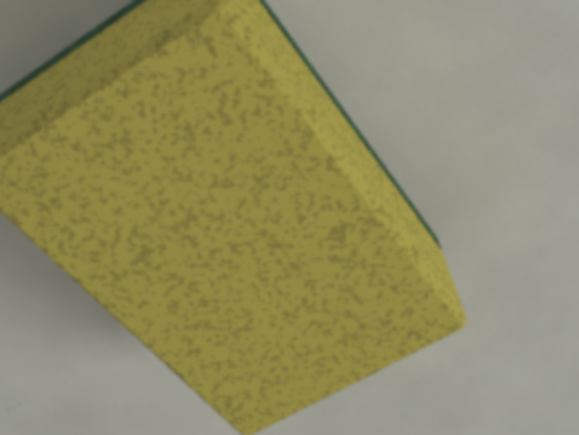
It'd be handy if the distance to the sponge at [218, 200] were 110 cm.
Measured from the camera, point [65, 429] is 27.5 cm away.
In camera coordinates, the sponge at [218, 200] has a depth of 18.5 cm.
